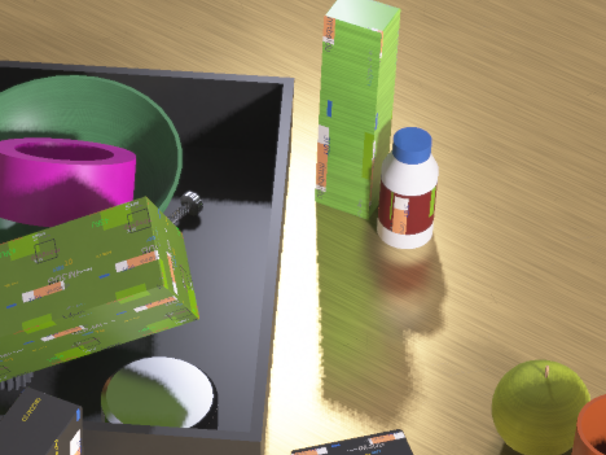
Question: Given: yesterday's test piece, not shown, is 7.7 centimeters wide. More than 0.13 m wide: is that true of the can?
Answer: no

